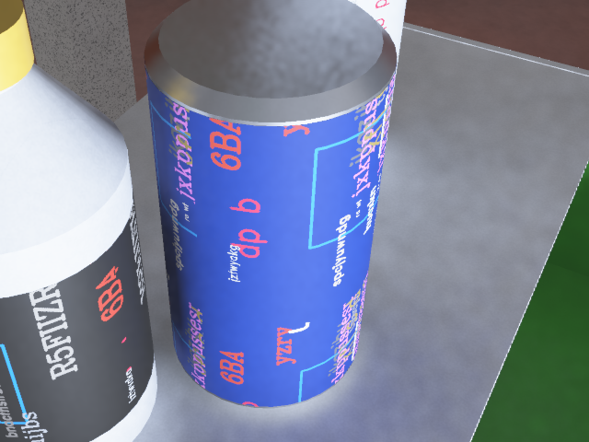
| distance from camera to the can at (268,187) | 8 inches. |
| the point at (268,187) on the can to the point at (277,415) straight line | 3.9 inches. |
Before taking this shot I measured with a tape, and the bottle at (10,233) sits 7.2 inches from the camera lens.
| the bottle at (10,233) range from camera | 7.2 inches. |
